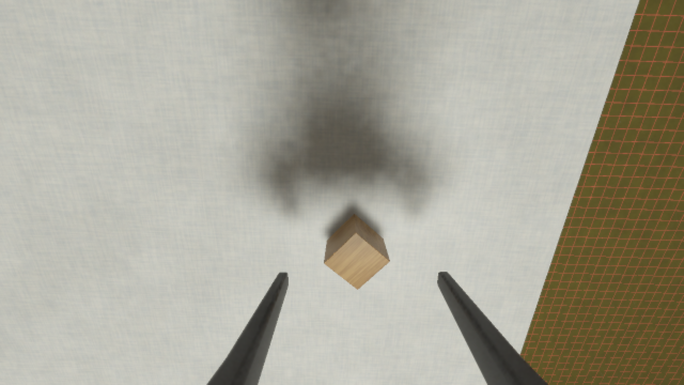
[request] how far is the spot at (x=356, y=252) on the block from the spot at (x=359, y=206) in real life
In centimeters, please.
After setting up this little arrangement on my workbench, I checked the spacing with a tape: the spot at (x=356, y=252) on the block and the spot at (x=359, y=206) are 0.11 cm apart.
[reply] 0.11 cm can't be right. It looks like about 4 cm.
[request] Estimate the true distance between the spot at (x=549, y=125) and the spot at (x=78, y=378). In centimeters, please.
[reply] About 53 cm
